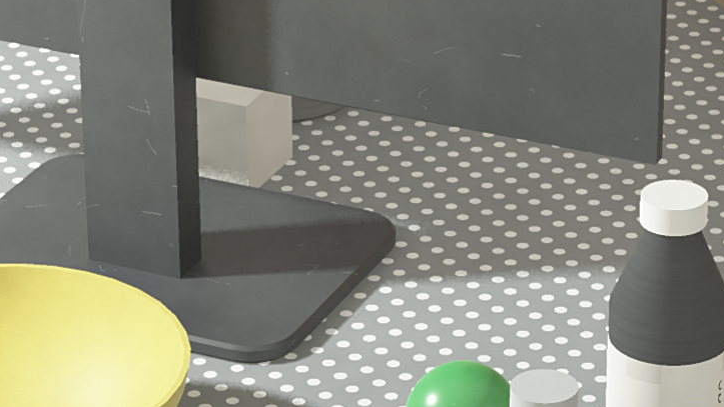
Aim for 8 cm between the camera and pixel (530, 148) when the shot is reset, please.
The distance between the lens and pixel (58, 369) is 176 cm.
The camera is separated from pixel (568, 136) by 177 cm.
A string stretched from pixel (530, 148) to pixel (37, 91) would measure 30 cm.
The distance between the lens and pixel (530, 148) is 204 cm.
